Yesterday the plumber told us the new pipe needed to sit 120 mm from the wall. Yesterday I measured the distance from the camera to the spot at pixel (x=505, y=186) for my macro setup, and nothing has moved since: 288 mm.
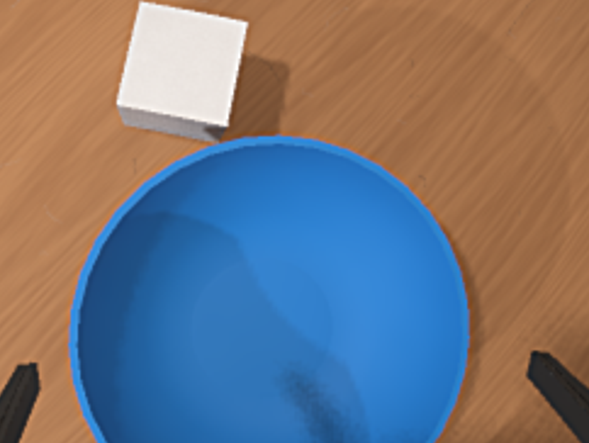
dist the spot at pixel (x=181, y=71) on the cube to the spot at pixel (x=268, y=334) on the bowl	112 mm
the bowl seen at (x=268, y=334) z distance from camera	261 mm
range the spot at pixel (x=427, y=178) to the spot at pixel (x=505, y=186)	40 mm
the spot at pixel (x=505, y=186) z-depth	288 mm
